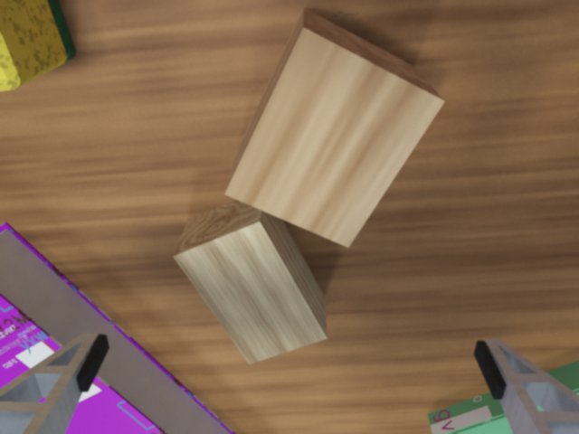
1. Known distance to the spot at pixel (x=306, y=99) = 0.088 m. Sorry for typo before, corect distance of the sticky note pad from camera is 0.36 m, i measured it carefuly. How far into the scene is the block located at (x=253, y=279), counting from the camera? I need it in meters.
It's 0.12 m away.
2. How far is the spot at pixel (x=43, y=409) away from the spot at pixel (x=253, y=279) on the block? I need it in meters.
Straight line: 0.054 m.
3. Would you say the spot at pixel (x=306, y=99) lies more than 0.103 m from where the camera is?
no
